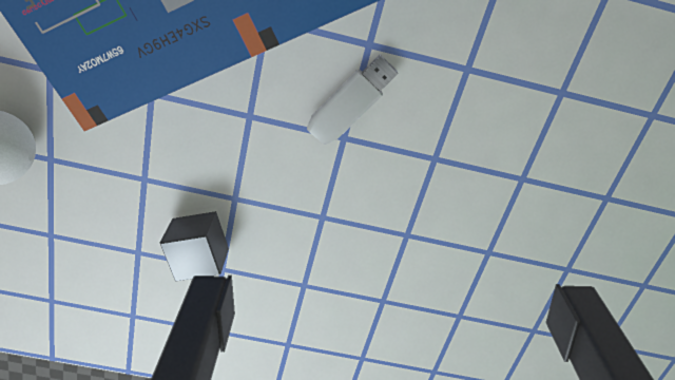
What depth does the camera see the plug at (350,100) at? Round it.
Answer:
Roughly 26 centimetres.
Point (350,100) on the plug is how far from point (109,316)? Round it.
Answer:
About 20 centimetres, straight-line.
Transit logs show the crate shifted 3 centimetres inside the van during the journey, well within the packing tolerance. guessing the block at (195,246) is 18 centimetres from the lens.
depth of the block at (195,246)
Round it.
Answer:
Roughly 28 centimetres from the viewpoint.
